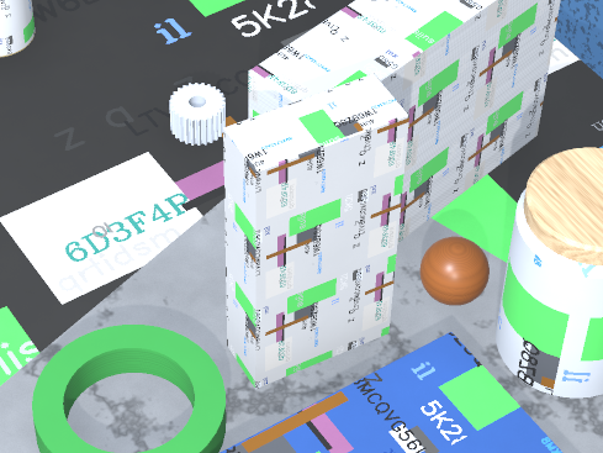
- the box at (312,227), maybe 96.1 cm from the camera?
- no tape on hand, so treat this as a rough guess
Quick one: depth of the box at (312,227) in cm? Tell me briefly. 93.5 cm, roughly.
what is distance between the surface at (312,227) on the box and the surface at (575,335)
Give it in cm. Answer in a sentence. That's roughly 16.4 cm.
